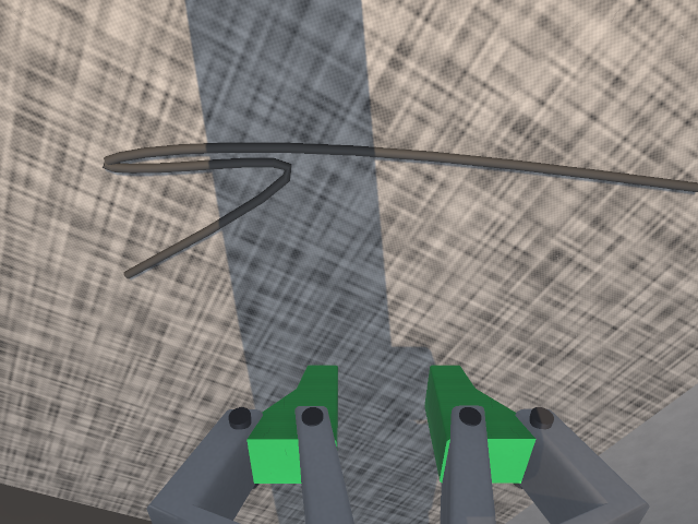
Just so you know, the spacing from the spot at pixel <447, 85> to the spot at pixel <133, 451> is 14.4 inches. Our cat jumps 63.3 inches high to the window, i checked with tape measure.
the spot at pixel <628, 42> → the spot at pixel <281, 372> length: 11.1 inches
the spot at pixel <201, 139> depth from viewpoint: 9.1 inches
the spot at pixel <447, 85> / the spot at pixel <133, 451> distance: 14.4 inches
